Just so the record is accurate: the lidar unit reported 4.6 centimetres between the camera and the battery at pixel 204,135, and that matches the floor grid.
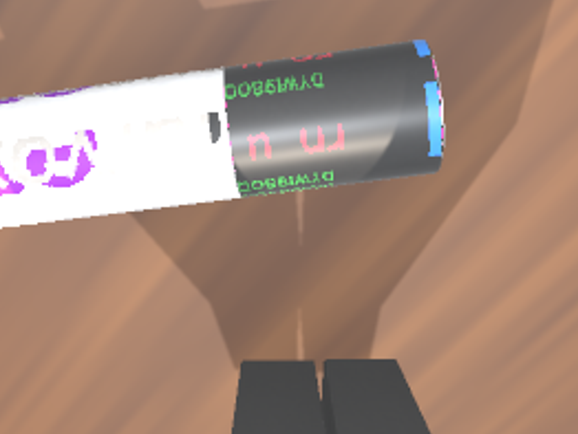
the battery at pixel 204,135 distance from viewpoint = 4.6 centimetres
